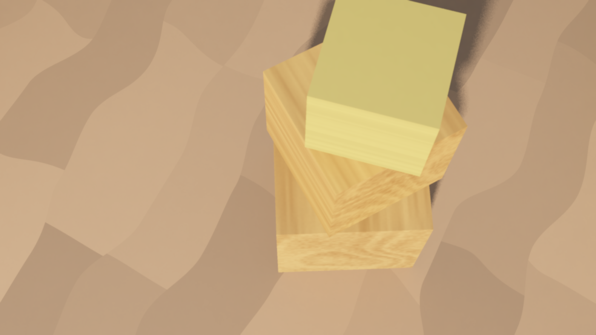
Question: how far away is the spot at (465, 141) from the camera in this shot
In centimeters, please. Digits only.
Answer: 29.6

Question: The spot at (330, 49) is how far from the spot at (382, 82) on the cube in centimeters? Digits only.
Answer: 1.4

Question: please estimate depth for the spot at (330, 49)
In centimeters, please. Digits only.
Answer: 18.3

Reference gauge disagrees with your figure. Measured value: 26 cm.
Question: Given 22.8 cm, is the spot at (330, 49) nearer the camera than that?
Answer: No

